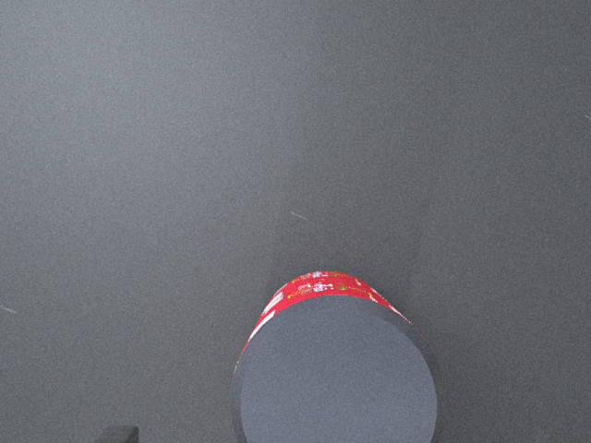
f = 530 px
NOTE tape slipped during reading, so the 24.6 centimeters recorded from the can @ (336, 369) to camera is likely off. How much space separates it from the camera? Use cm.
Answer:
Approx. 18 centimeters.
